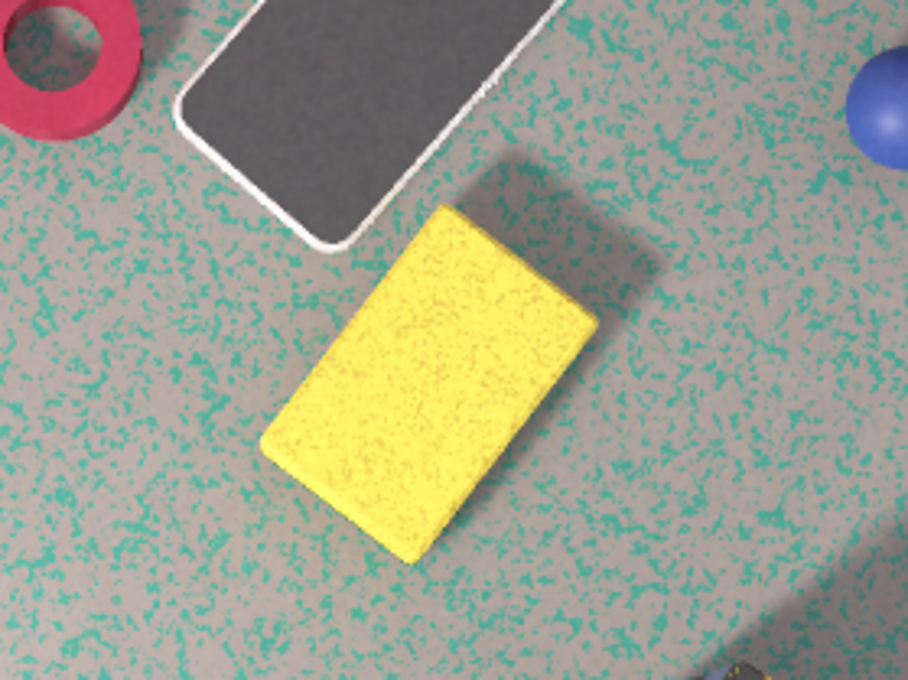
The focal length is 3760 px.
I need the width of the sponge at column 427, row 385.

Roughly 2.5 inches.

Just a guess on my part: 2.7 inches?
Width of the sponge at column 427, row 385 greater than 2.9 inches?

no

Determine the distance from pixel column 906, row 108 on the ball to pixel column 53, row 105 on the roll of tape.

Roughly 10.7 inches.

